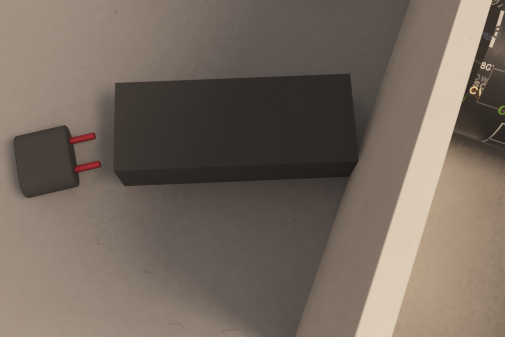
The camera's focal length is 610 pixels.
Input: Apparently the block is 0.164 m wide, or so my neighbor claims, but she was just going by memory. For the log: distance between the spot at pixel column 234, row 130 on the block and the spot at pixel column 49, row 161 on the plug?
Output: ~0.113 m
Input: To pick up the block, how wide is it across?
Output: ~0.063 m
